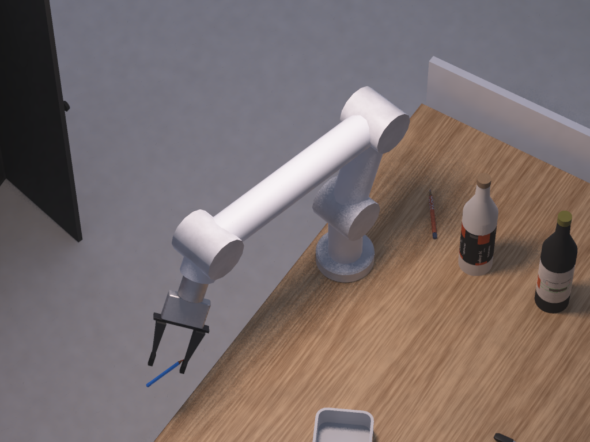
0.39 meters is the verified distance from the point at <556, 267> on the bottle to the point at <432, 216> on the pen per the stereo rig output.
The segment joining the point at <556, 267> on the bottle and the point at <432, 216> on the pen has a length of 0.39 meters.
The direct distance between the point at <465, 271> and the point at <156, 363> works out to 0.97 meters.
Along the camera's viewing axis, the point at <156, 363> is 5.33 meters out.
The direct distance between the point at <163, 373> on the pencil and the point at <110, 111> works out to 1.55 meters.
